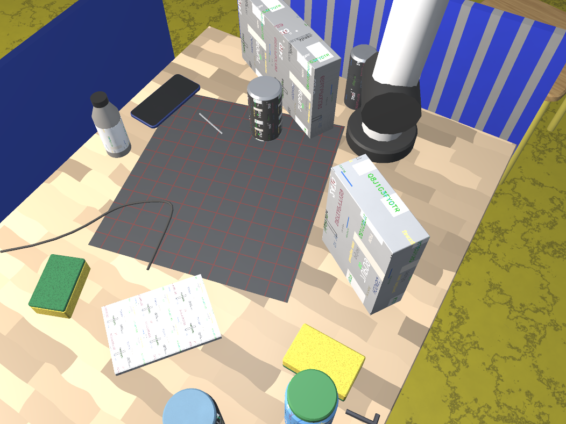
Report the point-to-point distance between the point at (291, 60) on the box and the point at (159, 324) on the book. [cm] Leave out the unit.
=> 53.3
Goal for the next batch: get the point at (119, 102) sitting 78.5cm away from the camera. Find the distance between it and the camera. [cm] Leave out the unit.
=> 132.4
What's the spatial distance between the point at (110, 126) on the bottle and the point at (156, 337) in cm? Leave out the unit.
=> 40.7
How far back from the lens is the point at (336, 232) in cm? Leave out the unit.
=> 83.8
